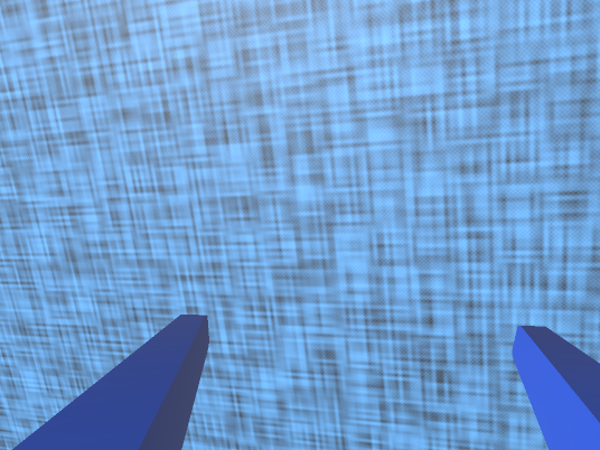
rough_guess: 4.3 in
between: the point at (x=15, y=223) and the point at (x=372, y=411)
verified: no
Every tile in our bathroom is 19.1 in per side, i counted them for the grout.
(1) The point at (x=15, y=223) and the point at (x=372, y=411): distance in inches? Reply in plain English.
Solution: Straight line: 5 in.
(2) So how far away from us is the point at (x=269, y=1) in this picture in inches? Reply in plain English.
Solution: The camera is 4.7 in from the point at (x=269, y=1).
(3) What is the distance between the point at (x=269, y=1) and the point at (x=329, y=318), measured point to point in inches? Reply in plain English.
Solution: Roughly 3.3 in in a straight line.
